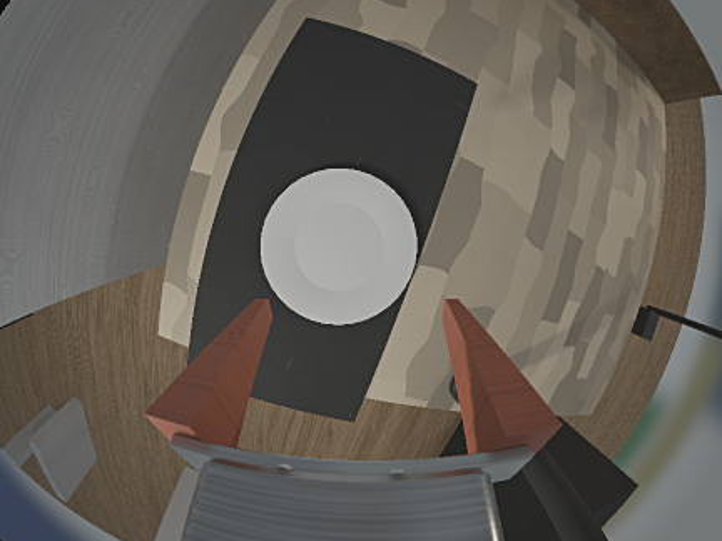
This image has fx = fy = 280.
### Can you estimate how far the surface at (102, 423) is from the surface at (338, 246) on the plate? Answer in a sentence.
A string stretched from the surface at (338, 246) on the plate to the surface at (102, 423) would measure 2.331 metres.

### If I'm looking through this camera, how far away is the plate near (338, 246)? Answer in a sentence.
Relative to the camera, the plate near (338, 246) sits at a depth of 0.414 metres.

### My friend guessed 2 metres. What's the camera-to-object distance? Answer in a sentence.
The distance between the lens and the plate near (338, 246) is 0.414 metres.

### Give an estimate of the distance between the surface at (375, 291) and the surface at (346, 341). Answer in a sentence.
The 3D distance between the surface at (375, 291) and the surface at (346, 341) comes to 0.095 metres.

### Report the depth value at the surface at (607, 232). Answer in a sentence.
Relative to the camera, the surface at (607, 232) sits at a depth of 0.487 metres.

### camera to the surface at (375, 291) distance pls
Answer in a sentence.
Seen from the camera, the surface at (375, 291) lies at a depth of 0.426 metres.

